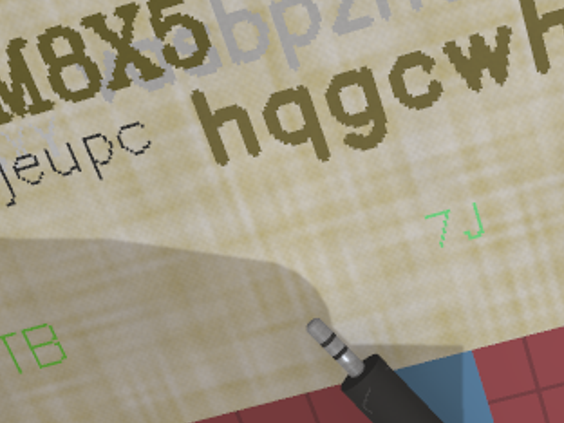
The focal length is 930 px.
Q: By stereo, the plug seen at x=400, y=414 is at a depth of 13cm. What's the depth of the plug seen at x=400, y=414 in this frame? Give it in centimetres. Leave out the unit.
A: 13
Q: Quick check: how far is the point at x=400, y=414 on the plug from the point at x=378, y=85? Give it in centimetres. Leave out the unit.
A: 5
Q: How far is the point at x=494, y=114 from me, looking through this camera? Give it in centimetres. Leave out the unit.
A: 12
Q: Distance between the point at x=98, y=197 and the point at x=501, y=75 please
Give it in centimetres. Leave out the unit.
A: 6
